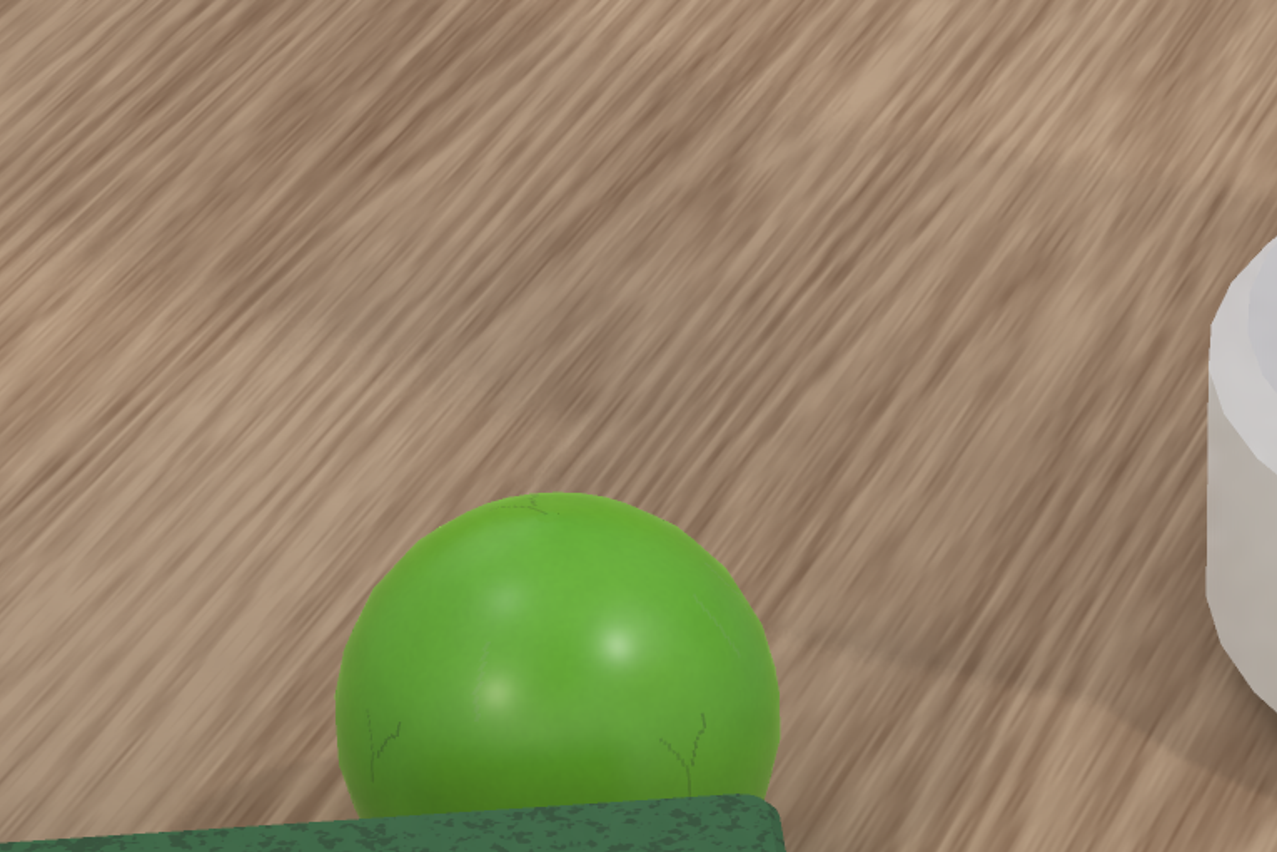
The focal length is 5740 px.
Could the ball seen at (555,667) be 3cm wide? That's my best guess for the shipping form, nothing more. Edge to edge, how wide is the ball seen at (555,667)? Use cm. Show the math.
Depth ≈ 54.8 cm
Edge pixels: (343, 660), (766, 640)
Size in pixels = √((766 − 343)² + (660 − 640)²) = 423 px
Physical size = depth × size in pixels / focal length = 54.8 × 423 / 5740 = 4.0 cm
